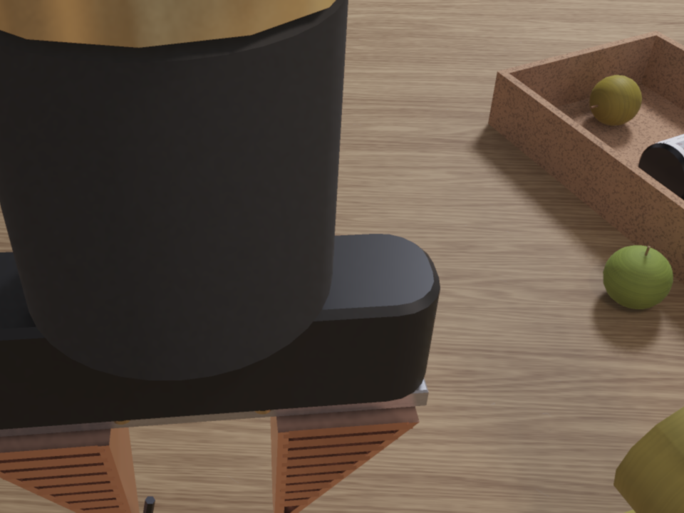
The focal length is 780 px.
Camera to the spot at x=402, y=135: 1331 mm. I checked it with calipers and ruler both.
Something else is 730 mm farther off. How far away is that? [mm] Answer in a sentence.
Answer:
Going by the figure you gave, it's 2061 mm.
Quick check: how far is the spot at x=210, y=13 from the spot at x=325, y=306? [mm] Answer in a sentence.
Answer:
The Euclidean distance from the spot at x=210, y=13 to the spot at x=325, y=306 measures 108 mm.
